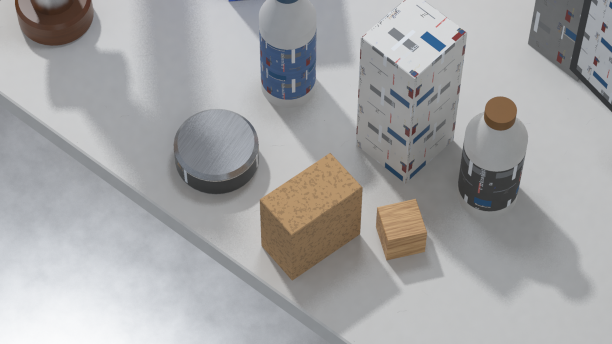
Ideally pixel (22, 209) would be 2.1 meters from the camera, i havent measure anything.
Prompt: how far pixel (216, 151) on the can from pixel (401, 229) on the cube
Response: 0.2 meters.

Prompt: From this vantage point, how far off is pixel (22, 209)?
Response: 2.82 meters.

